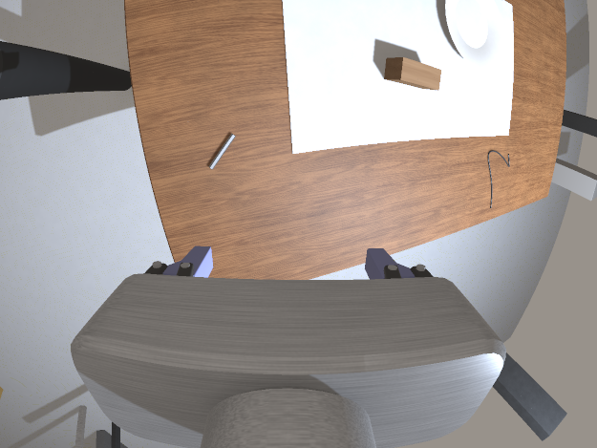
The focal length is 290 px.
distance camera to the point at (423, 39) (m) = 0.393
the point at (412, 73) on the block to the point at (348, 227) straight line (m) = 0.282
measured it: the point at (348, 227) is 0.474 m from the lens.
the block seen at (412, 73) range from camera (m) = 0.345
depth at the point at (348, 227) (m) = 0.474
